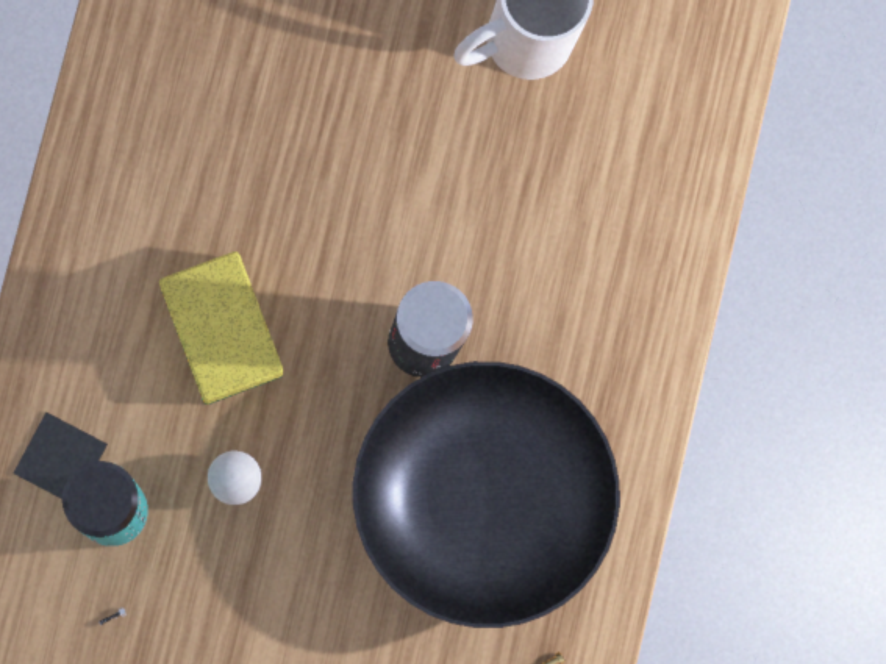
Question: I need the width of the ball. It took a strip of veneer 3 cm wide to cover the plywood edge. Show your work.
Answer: Distance ≈ 172.7 cm
Edge pixels: (208, 478), (260, 478)
Apparent span = 260 - 208 = 52 px
Focal length ≈ 2360 px
True span = distance · apparent span / focal length = 172.7 · 52 / 2360 = 3.8 cm
